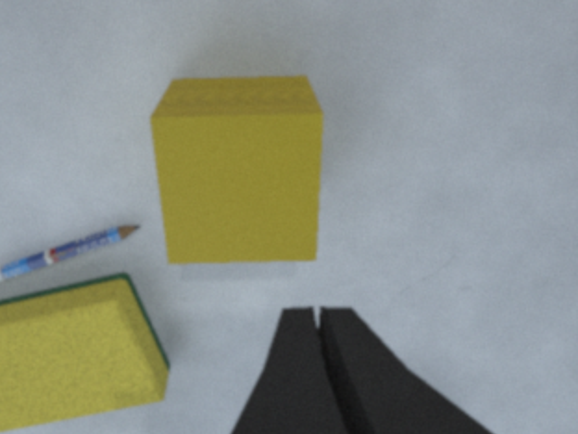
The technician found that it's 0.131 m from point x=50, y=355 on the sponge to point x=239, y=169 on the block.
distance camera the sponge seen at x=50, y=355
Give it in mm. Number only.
212
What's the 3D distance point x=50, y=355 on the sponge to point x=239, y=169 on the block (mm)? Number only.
131
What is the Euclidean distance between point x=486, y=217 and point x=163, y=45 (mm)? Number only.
149
